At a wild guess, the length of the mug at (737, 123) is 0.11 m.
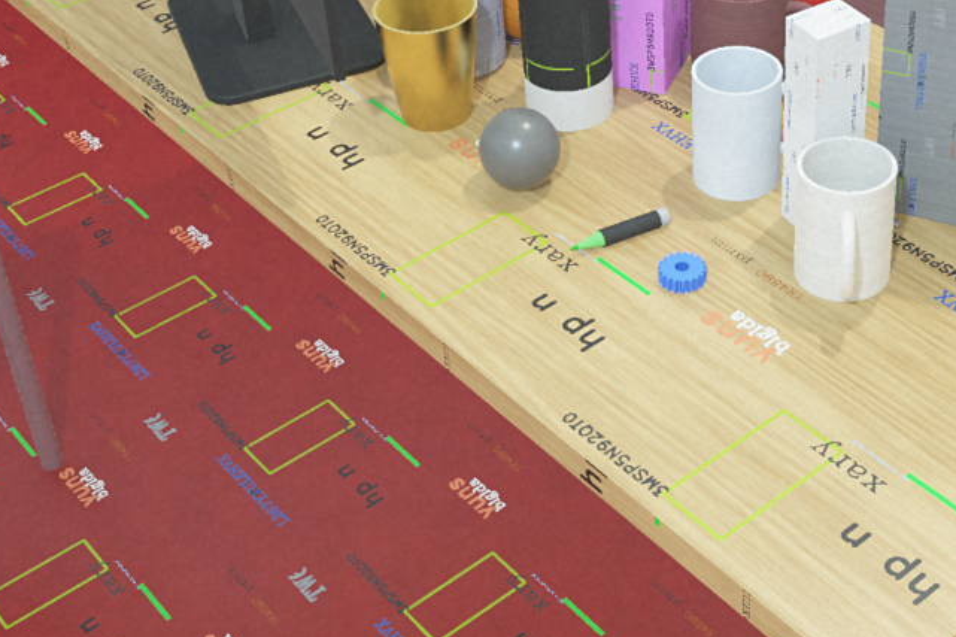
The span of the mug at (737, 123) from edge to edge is 0.07 m.
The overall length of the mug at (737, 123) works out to 0.12 m.
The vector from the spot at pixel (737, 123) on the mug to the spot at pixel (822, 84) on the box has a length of 0.1 m.
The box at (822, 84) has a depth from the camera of 1.23 m.
